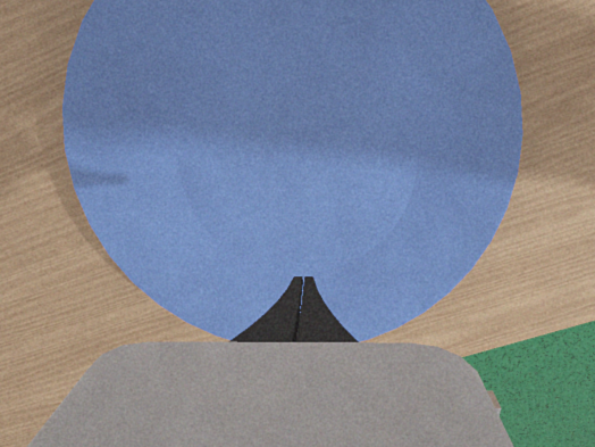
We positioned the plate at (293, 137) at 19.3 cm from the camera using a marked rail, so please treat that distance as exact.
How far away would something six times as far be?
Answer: That comes to 115.8 cm.
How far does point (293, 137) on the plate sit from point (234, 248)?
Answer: Straight line: 7.4 cm.
